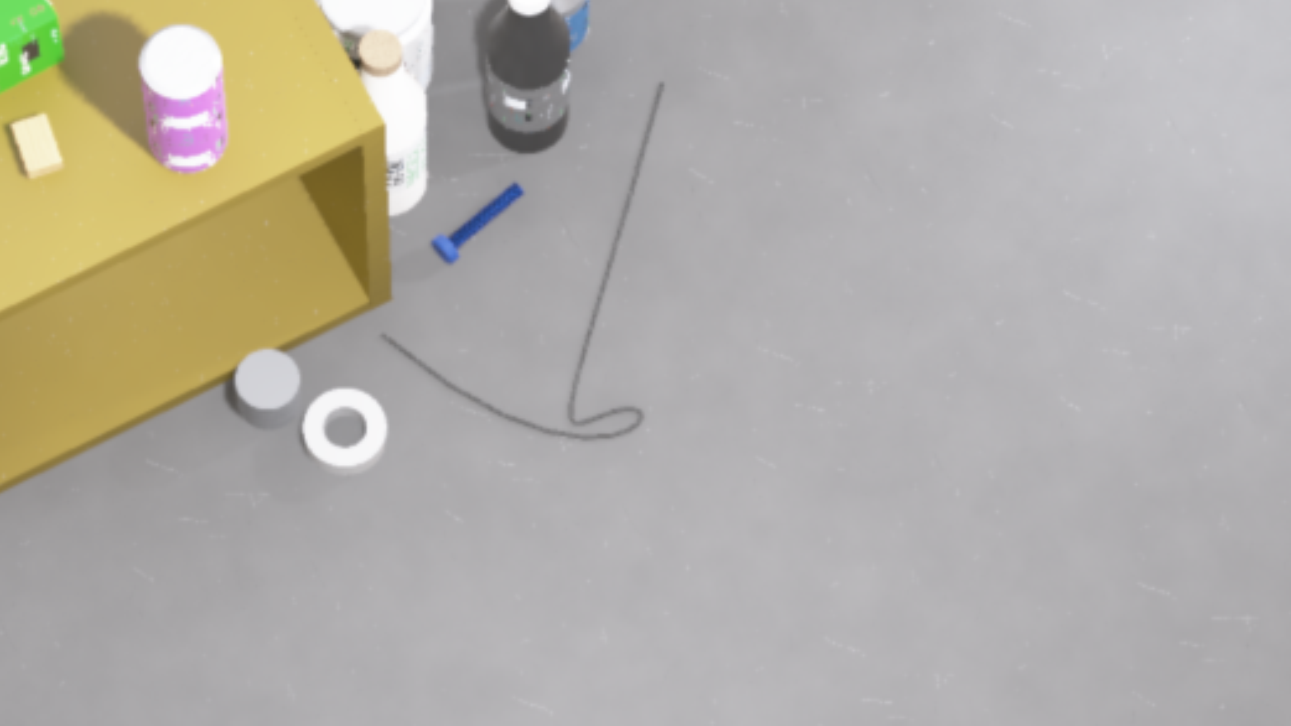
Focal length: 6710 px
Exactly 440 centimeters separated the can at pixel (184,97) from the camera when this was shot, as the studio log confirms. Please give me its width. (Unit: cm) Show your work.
Distance from the camera ≈ 440.0 cm (given)
Opposite edges: (144, 103), (220, 94)
Span in pixels = √((220 - 144)² + (103 - 94)²) = 77 px
True span = distance from the camera × span in pixels / focal length = 440.0 × 77 / 6710 = 5.0 cm
